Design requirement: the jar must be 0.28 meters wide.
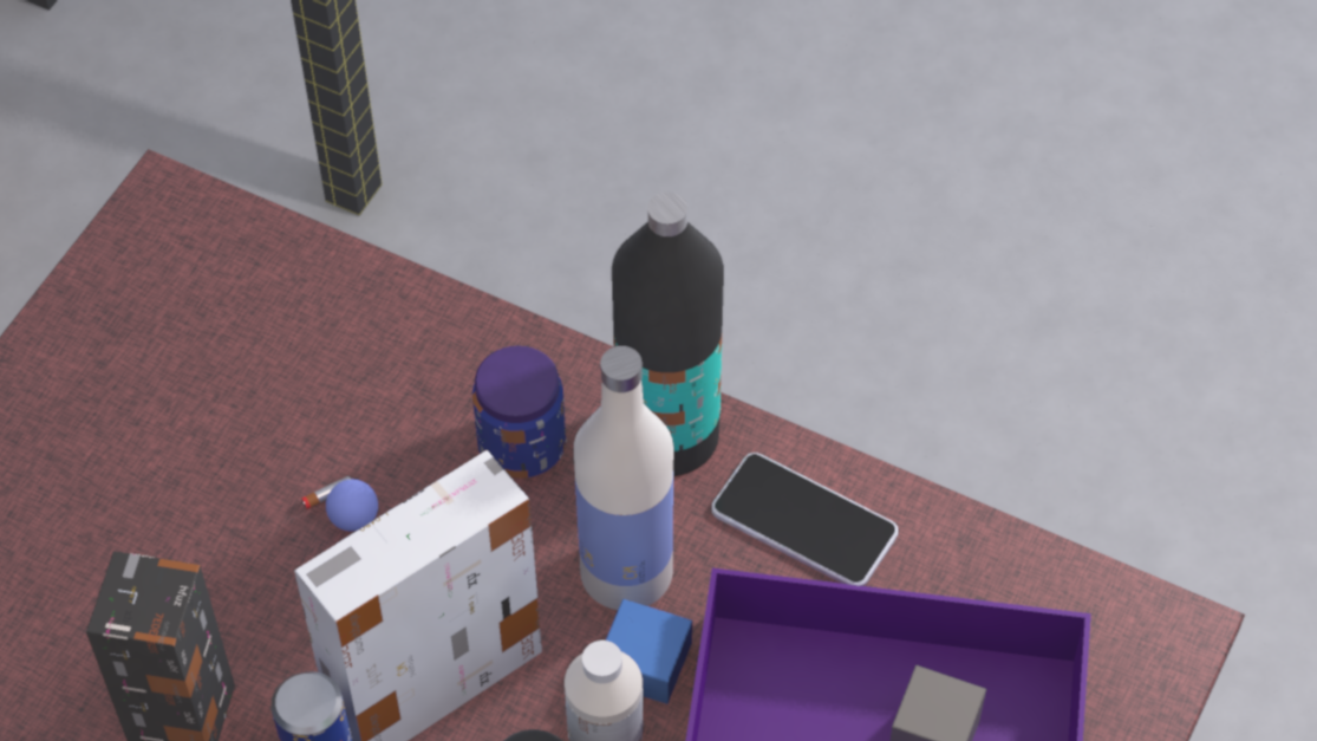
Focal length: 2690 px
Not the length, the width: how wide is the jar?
Maybe 0.07 meters.
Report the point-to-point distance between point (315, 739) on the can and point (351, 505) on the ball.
Roughly 0.27 meters in a straight line.
